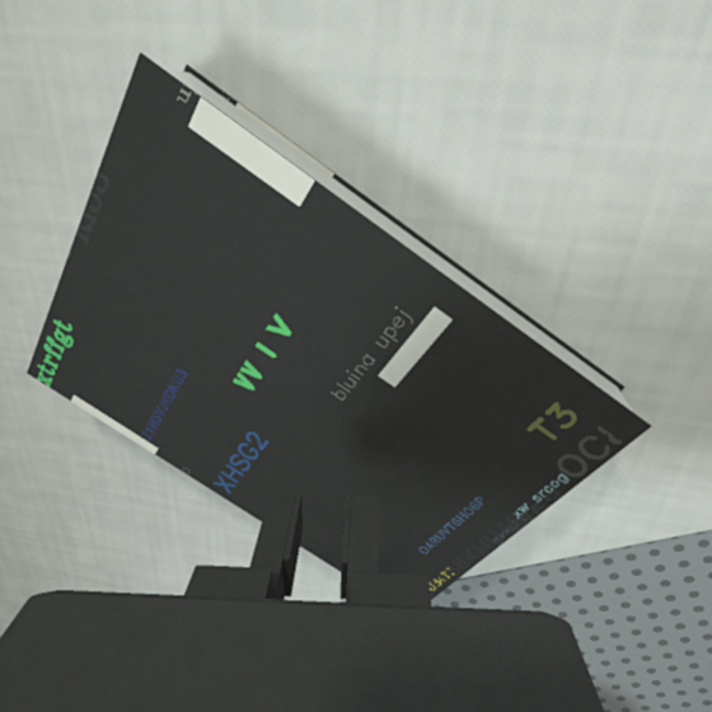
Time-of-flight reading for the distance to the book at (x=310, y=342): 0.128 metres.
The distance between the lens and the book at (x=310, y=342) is 0.128 metres.
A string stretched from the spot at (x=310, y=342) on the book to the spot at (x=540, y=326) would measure 0.065 metres.
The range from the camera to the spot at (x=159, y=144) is 0.113 metres.
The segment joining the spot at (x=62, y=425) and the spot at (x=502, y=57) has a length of 0.192 metres.
